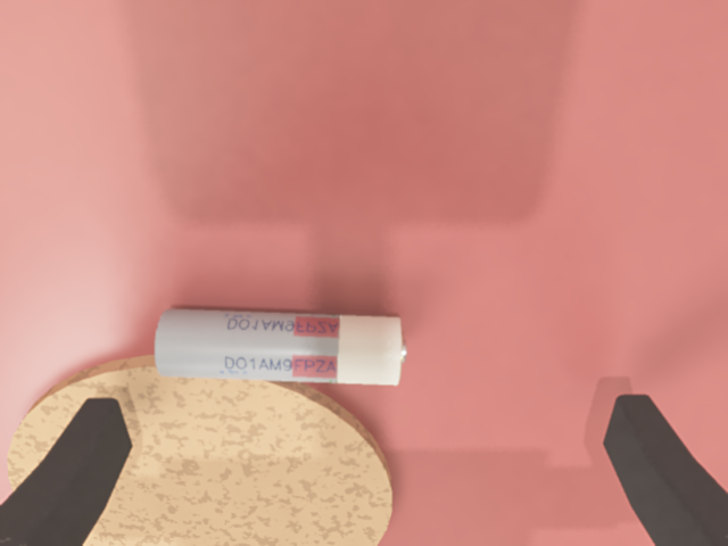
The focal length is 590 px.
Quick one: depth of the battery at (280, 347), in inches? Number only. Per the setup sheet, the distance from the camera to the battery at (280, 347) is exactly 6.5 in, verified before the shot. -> 6.5
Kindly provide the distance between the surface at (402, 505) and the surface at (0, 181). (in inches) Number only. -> 7.1
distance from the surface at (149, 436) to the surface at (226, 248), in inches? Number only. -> 3.2
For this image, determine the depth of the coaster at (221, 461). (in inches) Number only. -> 8.4
